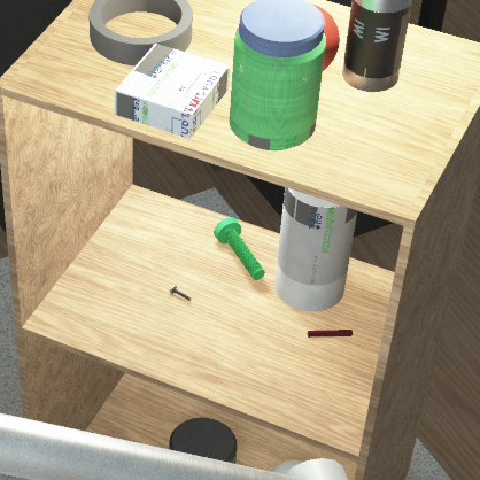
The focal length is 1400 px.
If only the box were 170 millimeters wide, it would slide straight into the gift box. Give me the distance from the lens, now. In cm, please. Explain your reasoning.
Real size ≈ 8.2 cm
Edges: (127, 76), (216, 104)
Size in pixels = √((216 - 127)² + (104 - 76)²) = 93 px
Distance = focal length · real size / size in pixels = 1400 · 8.2 / 93 = 123.4 cm
